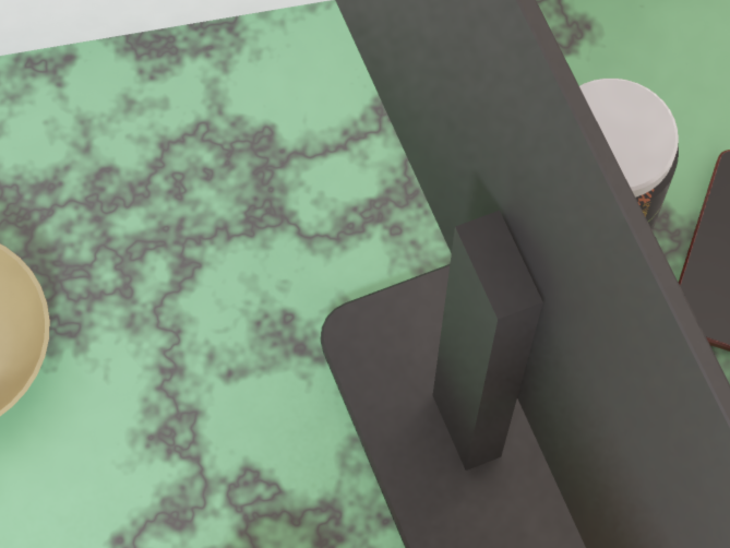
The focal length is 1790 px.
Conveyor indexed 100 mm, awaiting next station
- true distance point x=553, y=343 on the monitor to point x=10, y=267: 426 mm.
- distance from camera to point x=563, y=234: 829 mm.
